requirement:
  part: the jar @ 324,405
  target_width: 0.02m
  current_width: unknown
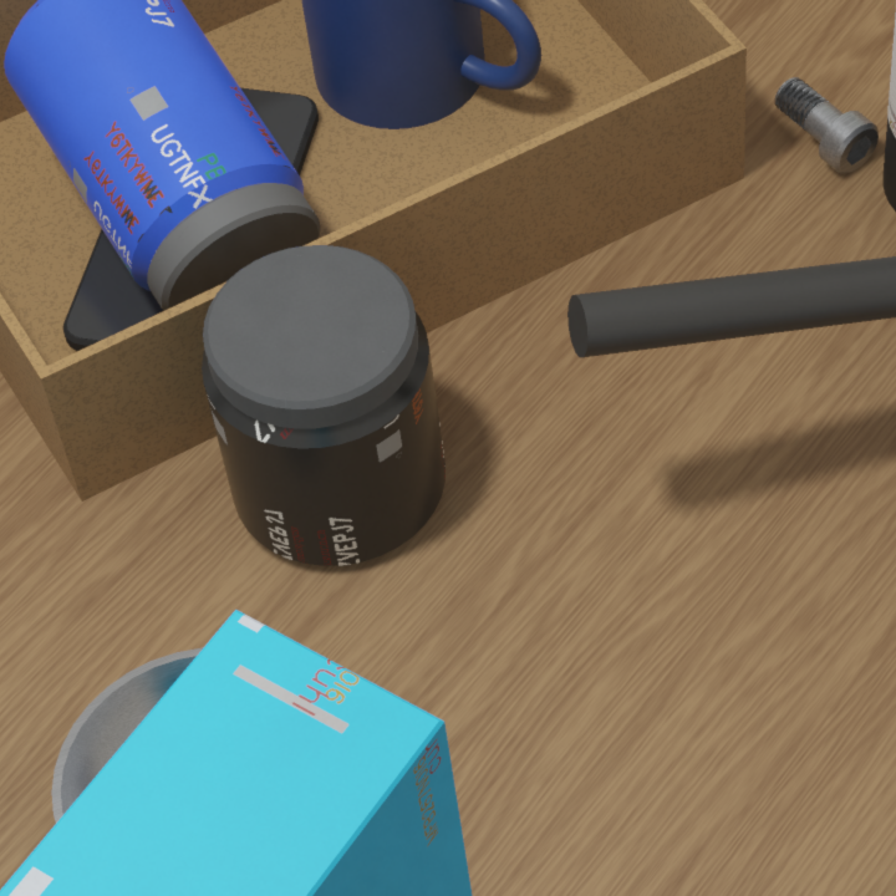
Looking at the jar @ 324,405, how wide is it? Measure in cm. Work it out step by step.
Depth: about 91.2 cm
Opposite edges: (214, 423), (435, 387)
Apparent size = sqrt((435 - 214)^2 + (423 - 387)^2) = 224 px
Focal length: about 2600 px
Physical size = depth * apparent size / focal length = 91.2 * 224 / 2600 = 7.9 cm
